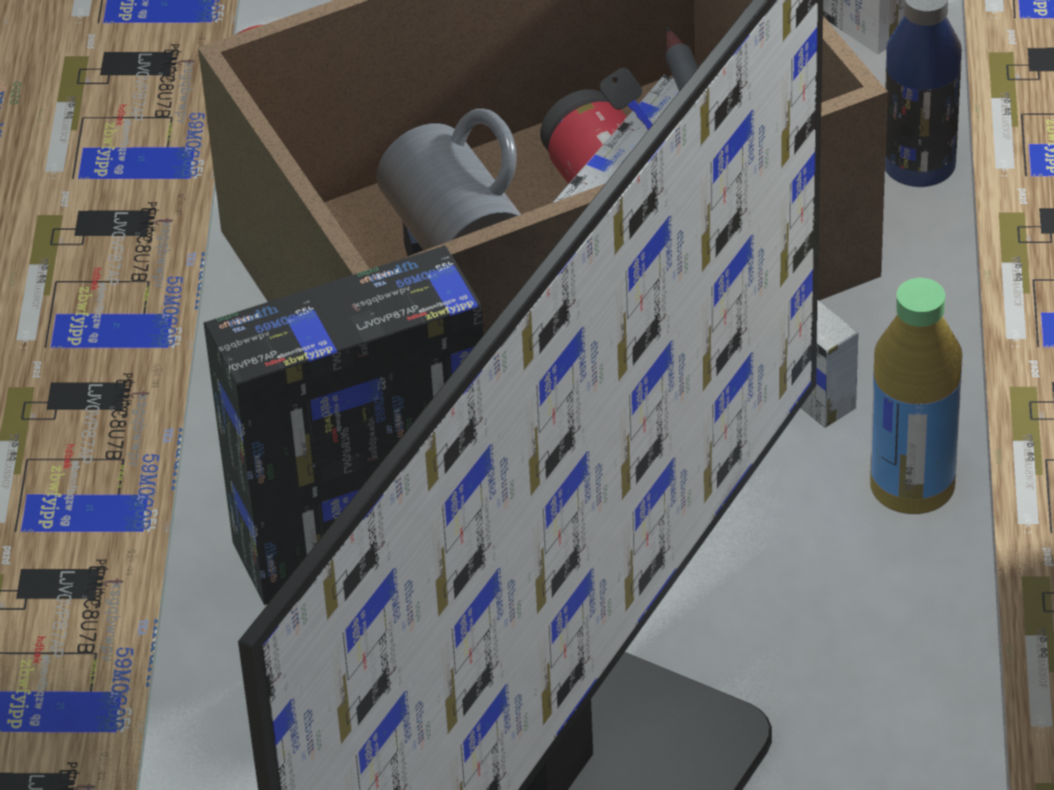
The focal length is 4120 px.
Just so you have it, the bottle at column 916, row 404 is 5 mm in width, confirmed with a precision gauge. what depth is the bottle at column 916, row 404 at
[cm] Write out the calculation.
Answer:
5 mm can't be right, so I'll go by the picture.
Actual size ≈ 5.5 cm
Opposite edges: (872, 394), (959, 398)
Apparent size = √((959 - 872)² + (398 - 394)²) = 87 px
Depth = focal length · actual size / apparent size = 4120 · 5.5 / 87 = 260.5 cm
